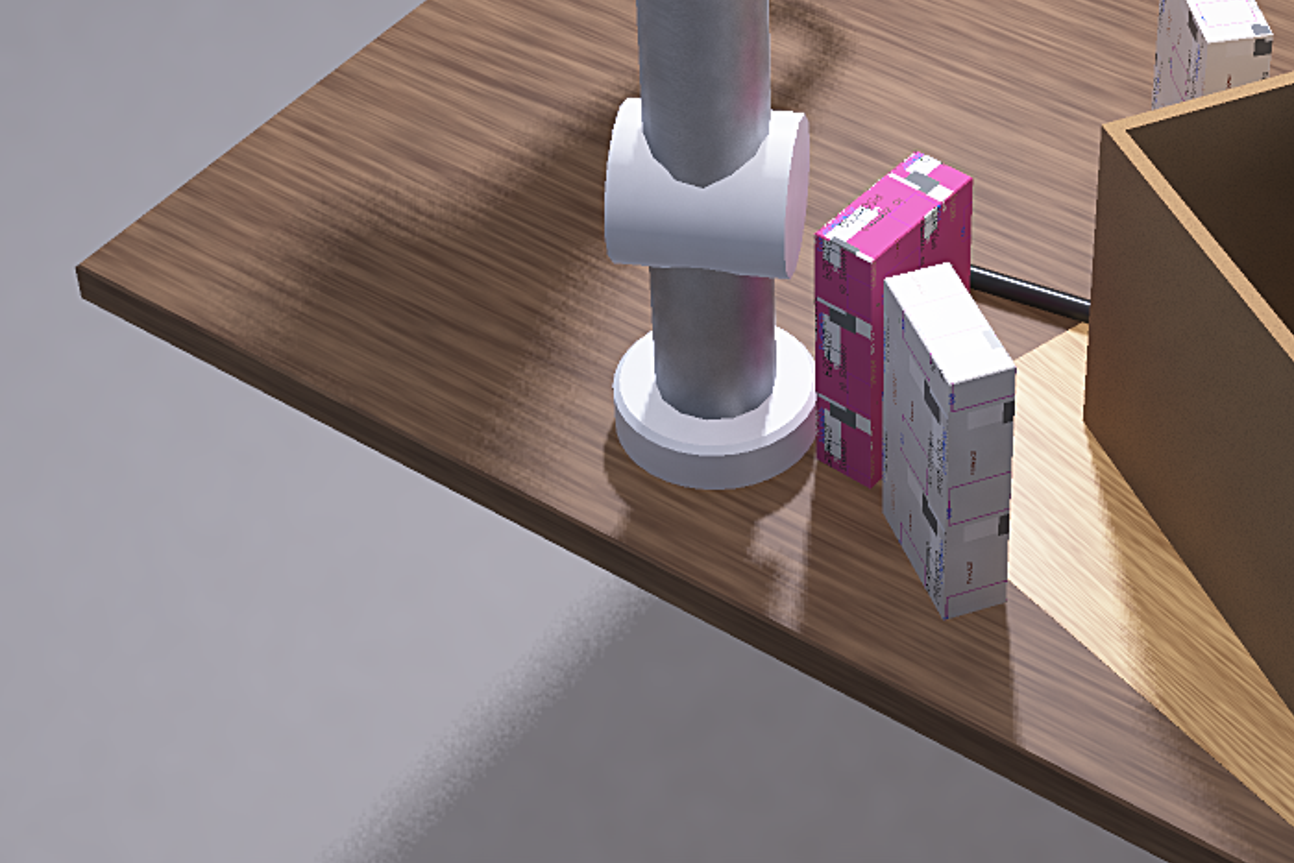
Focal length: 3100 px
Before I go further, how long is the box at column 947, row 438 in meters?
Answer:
0.2
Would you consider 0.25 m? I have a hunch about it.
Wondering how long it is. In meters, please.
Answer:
0.2
